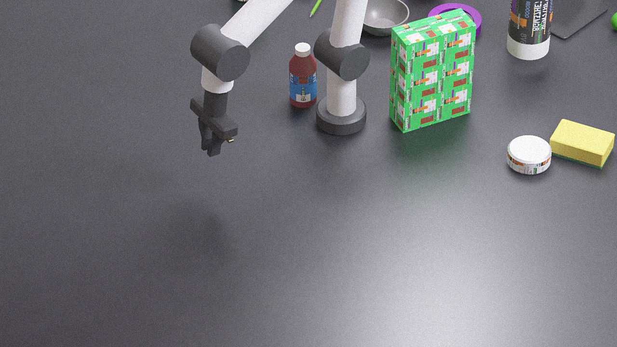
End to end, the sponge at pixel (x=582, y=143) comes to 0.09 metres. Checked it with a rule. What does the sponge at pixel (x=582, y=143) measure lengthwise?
0.09 metres
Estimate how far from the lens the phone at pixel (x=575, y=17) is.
3.03 metres
